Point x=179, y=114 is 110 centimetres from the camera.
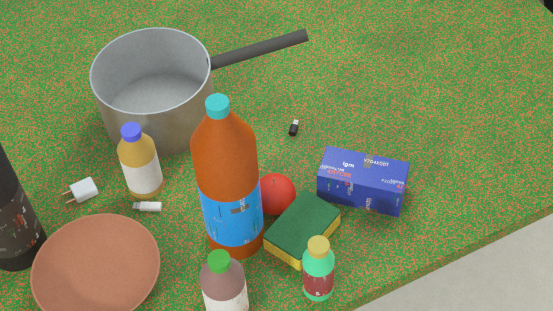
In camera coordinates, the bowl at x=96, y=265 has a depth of 104.6 centimetres.
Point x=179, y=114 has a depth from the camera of 110 centimetres.
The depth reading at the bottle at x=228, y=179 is 90.6 centimetres.
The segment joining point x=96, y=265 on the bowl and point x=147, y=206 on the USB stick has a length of 10.9 centimetres.
